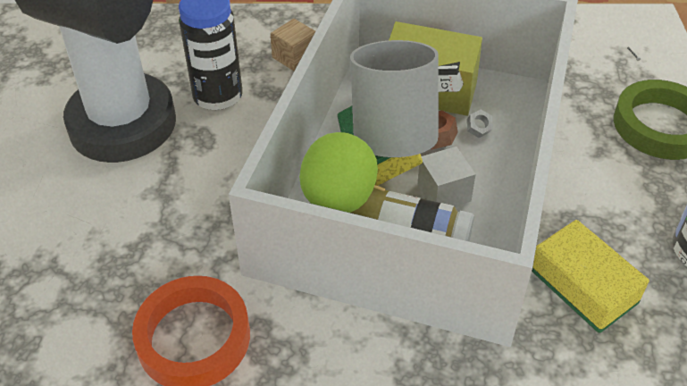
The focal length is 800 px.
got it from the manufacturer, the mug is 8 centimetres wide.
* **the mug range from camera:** 74 centimetres
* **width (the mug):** 8 centimetres
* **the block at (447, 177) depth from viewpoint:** 81 centimetres
